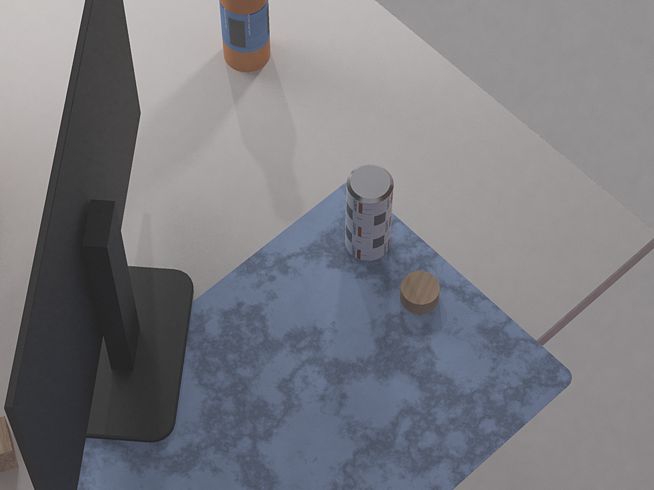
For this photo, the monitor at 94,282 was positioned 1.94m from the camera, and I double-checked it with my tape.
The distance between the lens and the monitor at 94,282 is 1.94m.
